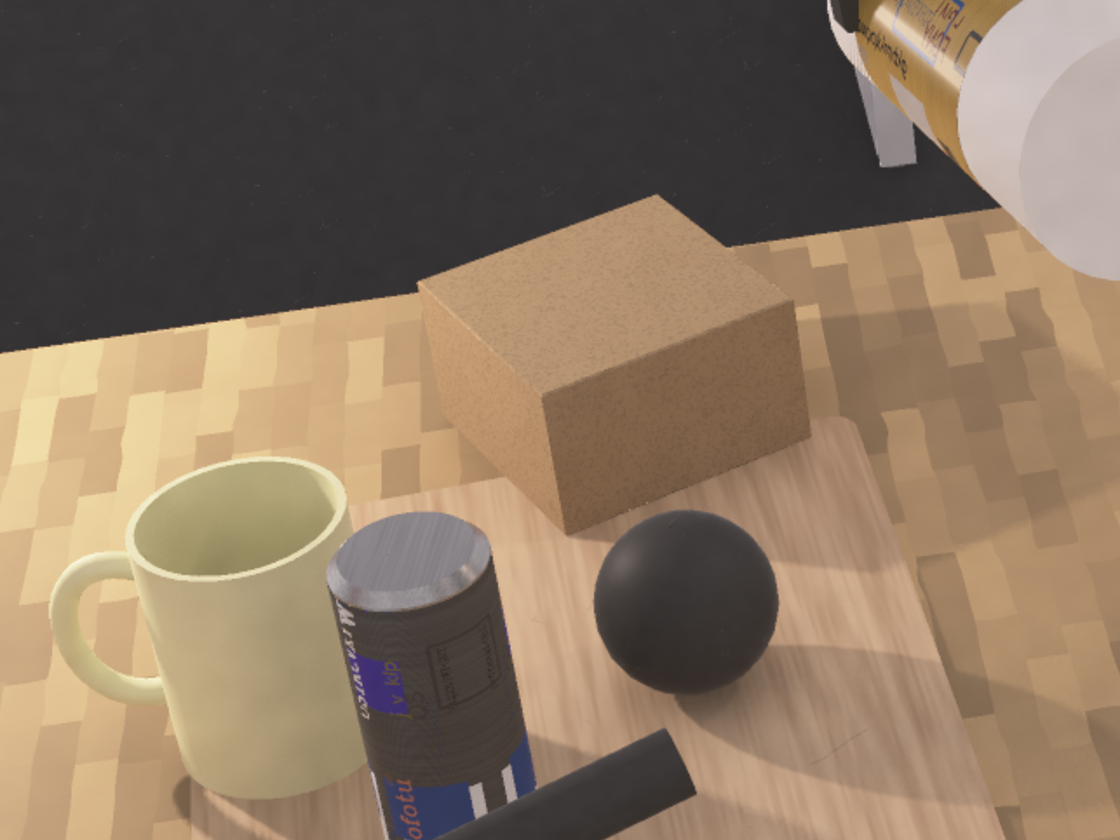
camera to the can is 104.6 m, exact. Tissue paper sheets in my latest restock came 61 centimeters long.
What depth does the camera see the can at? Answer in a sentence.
Roughly 104.6 centimeters. The 104.6 m figure must have the wrong number or unit.
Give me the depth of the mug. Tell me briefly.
113.2 centimeters.
